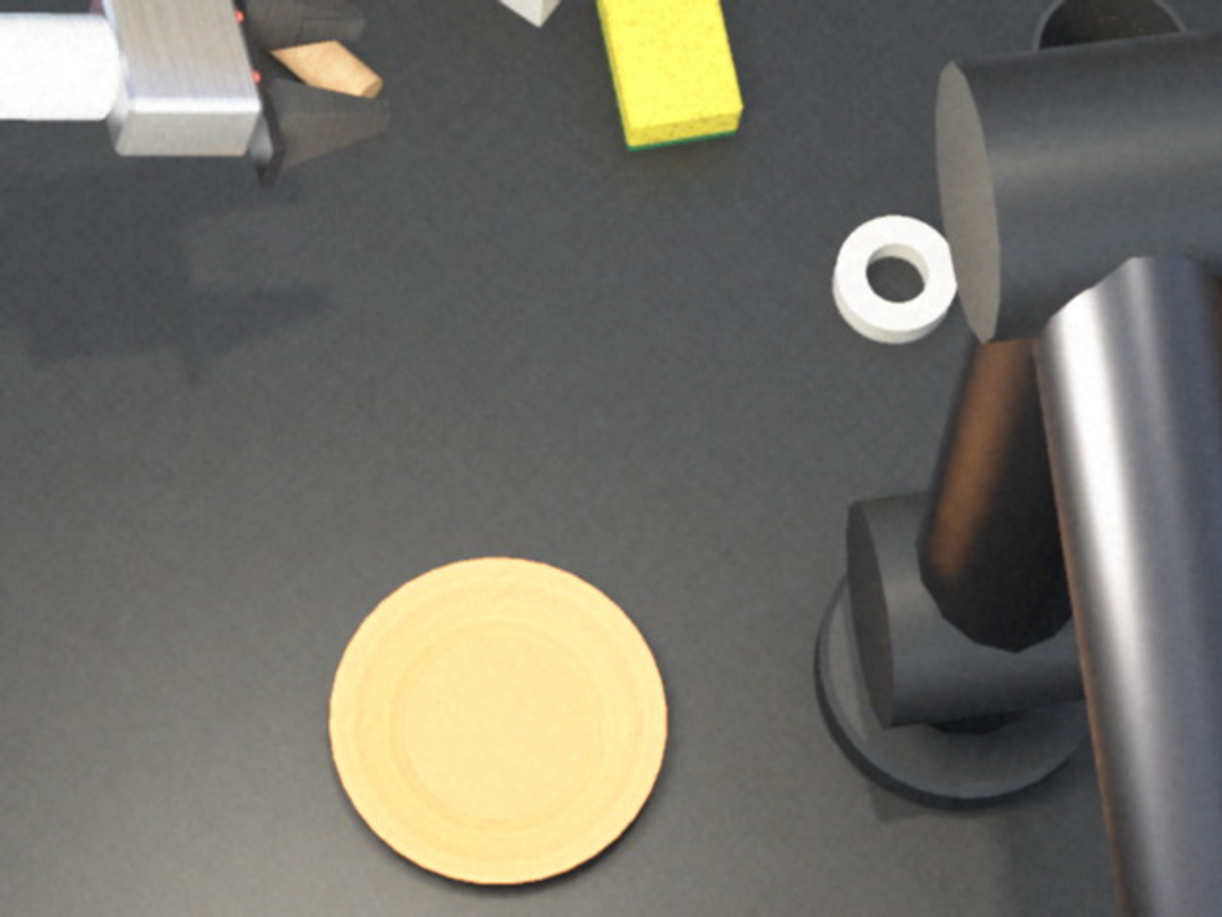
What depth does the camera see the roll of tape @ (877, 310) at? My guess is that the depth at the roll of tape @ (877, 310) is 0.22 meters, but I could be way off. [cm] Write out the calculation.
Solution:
Physical size ~ 5.9 cm
Endpoints: (841, 253), (948, 306)
Apparent size = sqrt((948 - 841)**2 + (306 - 253)**2) = 119 px
Focal length ~ 4370 px
Distance from the camera = focal length * physical size / apparent size = 4370 * 5.9 / 119 = 216.7 cm
